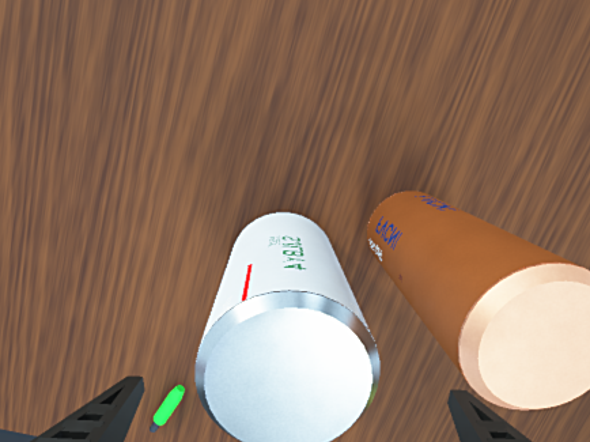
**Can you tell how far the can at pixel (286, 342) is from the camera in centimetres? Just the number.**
12.5

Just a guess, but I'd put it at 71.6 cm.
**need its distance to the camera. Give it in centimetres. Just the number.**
12.5

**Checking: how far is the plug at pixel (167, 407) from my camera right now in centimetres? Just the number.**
26.1

